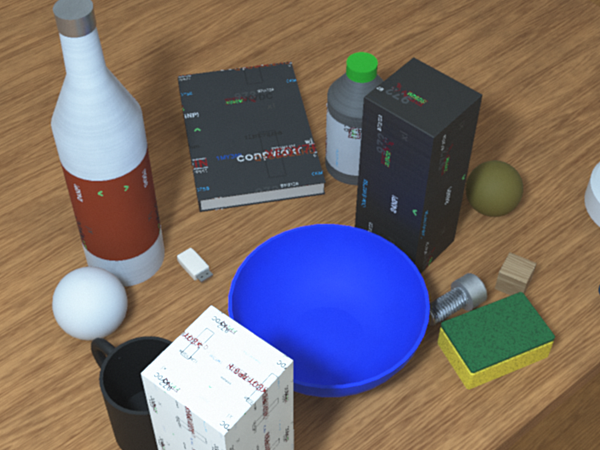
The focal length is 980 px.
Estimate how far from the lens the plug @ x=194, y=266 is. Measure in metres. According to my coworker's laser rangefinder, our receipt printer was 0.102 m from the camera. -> ~0.946 m
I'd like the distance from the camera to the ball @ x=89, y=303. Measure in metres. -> ~0.856 m
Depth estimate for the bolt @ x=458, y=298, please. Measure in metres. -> ~0.906 m
